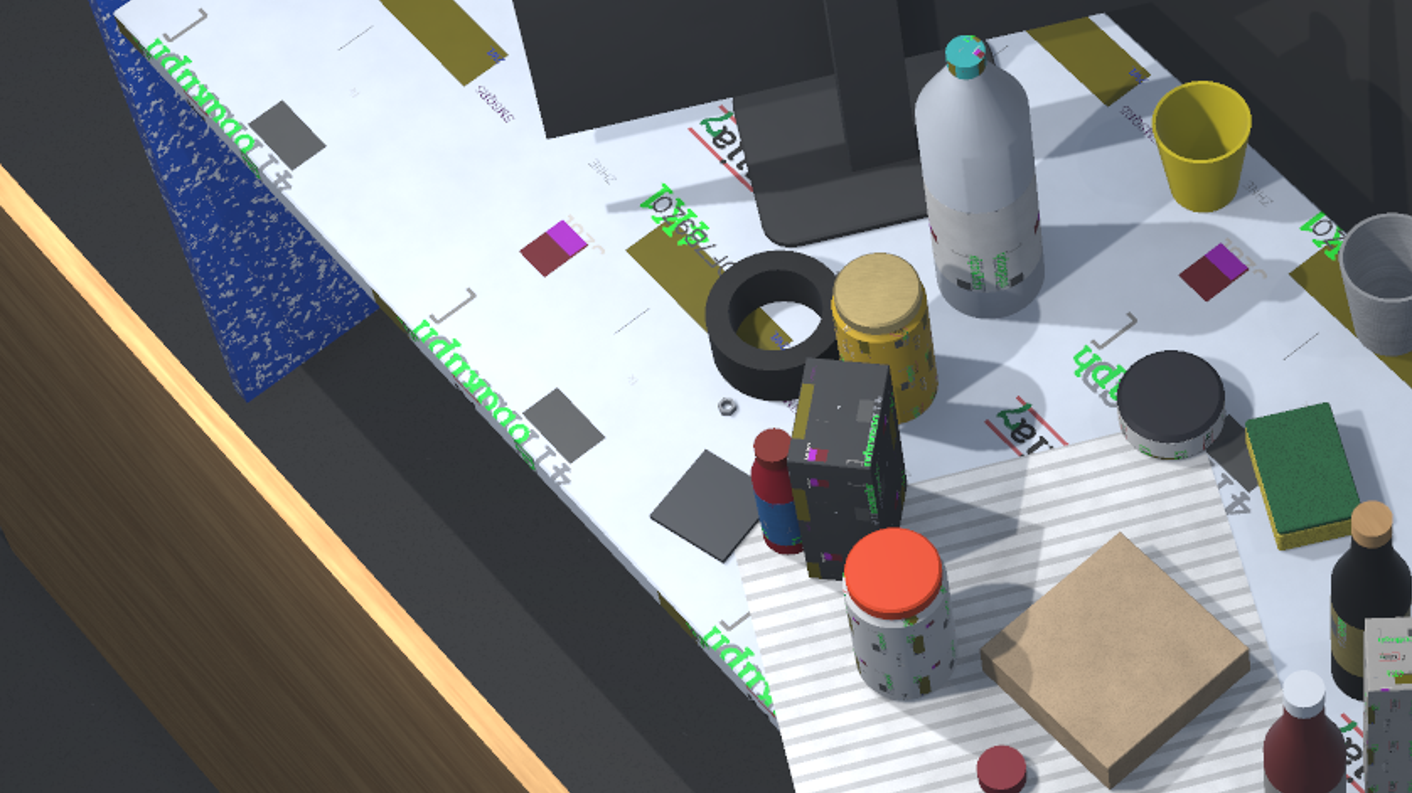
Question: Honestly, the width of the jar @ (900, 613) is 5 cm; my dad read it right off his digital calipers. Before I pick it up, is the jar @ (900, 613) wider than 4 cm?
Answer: yes

